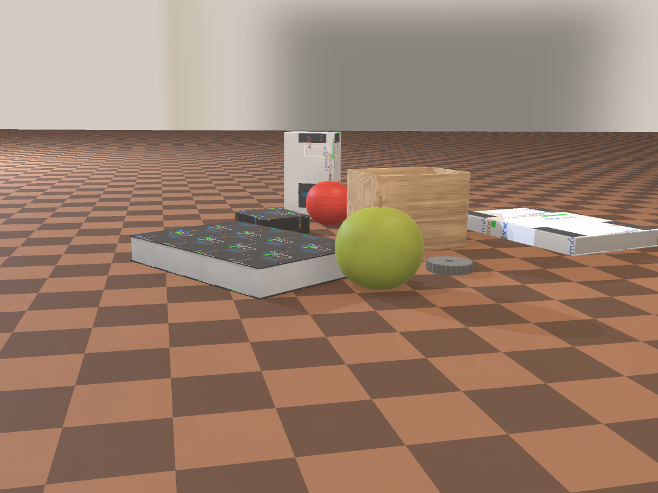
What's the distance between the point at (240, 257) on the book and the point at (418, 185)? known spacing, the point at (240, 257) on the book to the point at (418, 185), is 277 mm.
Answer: 277 mm
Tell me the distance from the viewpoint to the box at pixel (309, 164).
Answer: 1091 mm
